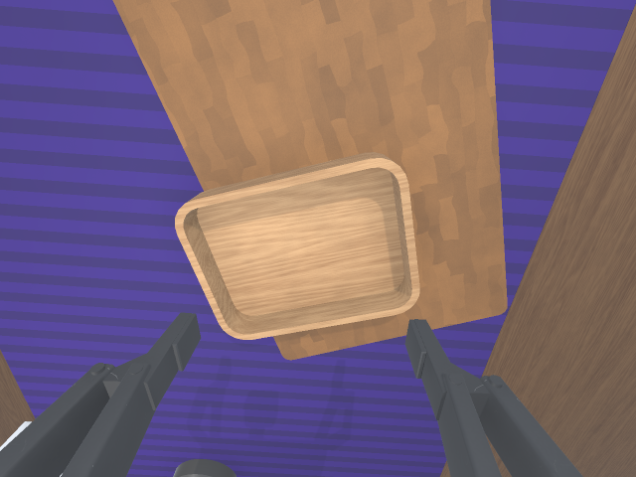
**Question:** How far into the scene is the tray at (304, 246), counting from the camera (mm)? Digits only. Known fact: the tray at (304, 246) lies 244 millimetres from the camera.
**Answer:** 244

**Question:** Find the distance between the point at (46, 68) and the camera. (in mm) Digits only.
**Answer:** 197

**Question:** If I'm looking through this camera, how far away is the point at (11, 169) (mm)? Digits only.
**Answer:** 226

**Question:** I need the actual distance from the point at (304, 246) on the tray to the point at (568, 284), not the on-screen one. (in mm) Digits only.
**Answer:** 1206

